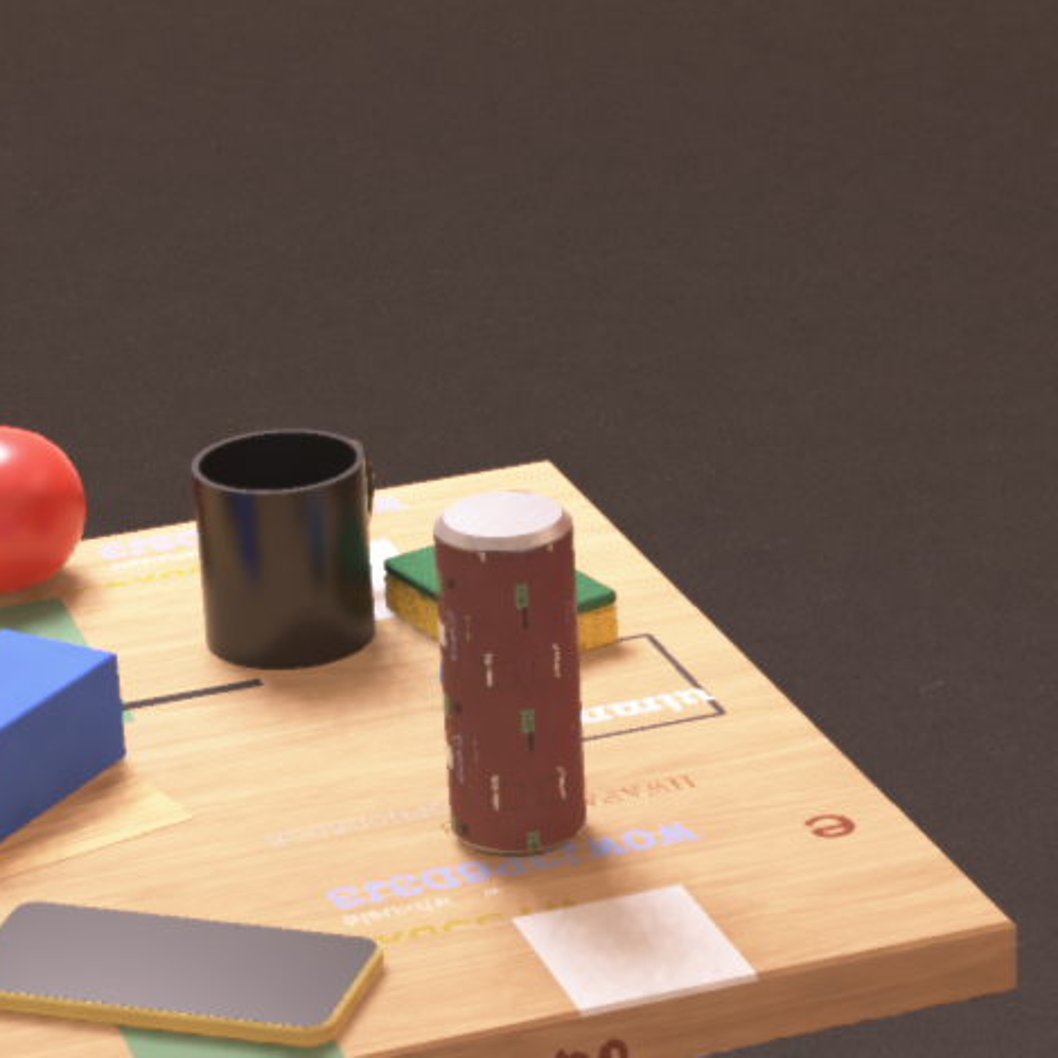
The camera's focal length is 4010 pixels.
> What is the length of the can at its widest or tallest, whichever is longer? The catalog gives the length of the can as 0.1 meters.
0.1 meters
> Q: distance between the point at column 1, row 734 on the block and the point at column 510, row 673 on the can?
0.15 meters
